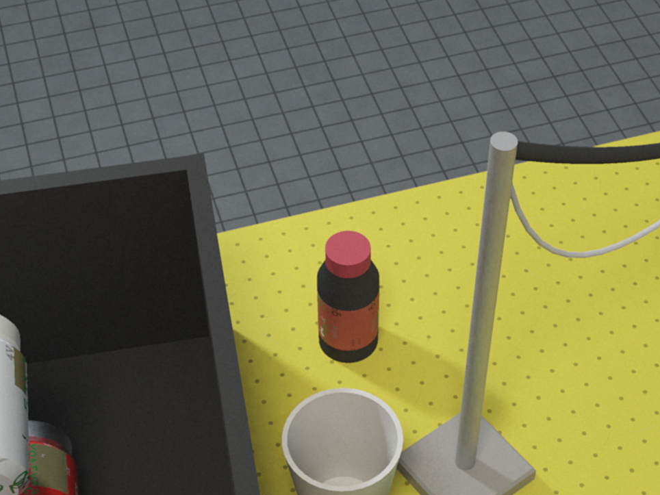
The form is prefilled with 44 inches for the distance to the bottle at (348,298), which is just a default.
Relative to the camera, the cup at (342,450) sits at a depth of 32.4 inches.
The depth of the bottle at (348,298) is 33.6 inches.
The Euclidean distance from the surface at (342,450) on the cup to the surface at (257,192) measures 52.4 inches.
